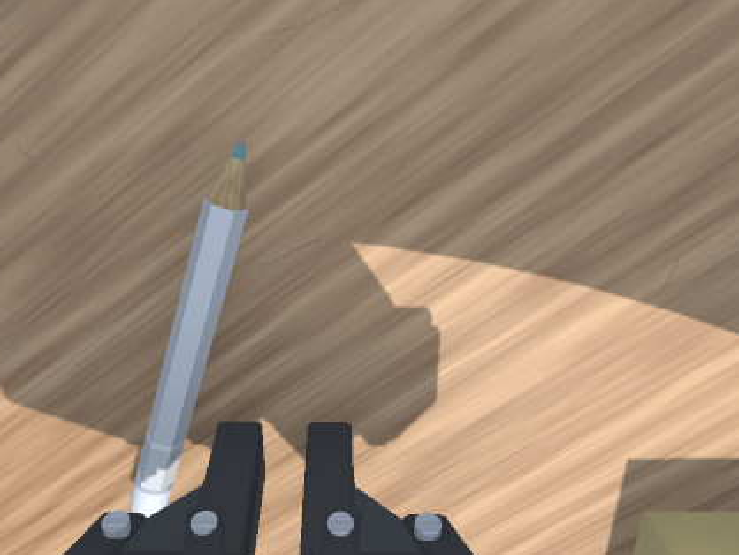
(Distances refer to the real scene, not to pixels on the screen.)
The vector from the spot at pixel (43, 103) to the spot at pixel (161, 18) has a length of 2.6 centimetres.
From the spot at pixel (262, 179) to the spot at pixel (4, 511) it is 10.2 centimetres.
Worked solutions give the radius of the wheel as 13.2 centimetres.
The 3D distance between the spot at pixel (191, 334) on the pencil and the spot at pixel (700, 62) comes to 10.4 centimetres.
